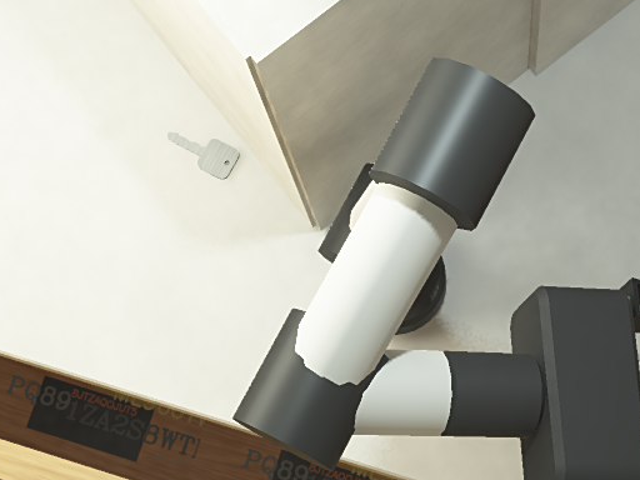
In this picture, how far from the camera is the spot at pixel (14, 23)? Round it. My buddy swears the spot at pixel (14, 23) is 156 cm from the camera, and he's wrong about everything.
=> 153 cm
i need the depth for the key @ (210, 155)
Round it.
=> 149 cm
